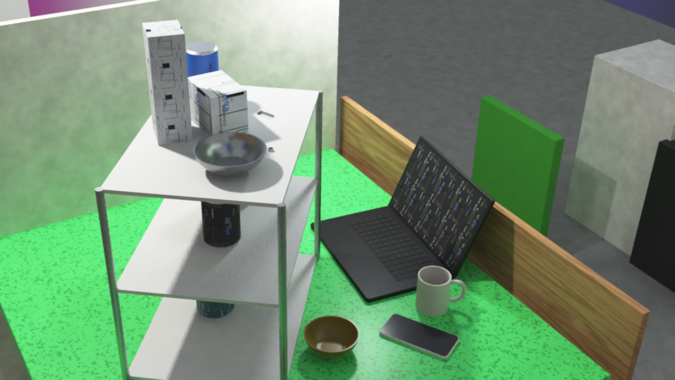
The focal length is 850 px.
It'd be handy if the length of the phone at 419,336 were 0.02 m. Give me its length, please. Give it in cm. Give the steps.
Depth ≈ 178.4 cm
Edges: (385, 323), (453, 349)
Apparent size = sqrt((453 - 385)^2 + (349 - 323)^2) = 73 px
True size = depth * apparent size / focal length = 178.4 * 73 / 850 = 15.3 cm
